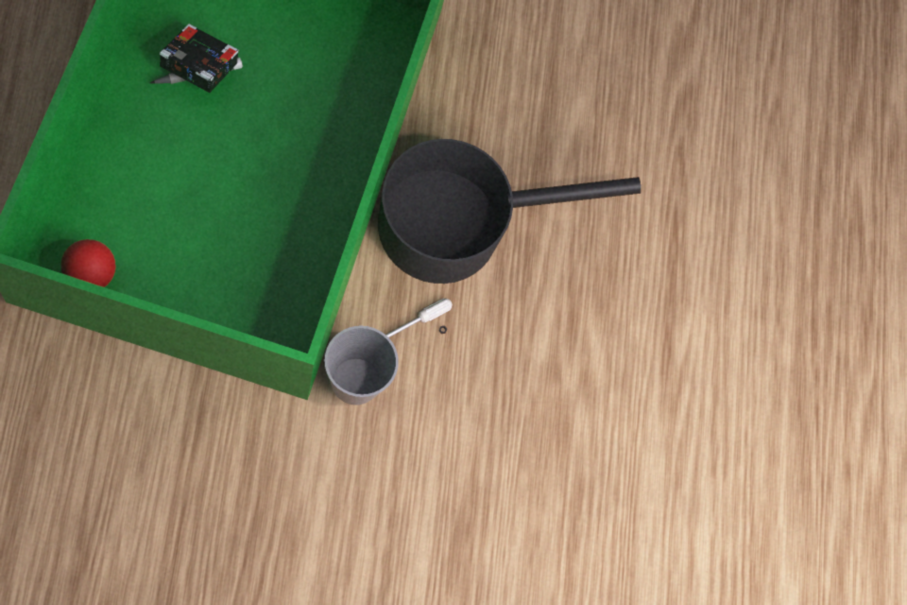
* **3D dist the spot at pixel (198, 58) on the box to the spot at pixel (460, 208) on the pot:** 1.3ft.
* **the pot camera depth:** 6.1ft.
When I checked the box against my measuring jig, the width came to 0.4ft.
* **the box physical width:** 0.4ft.
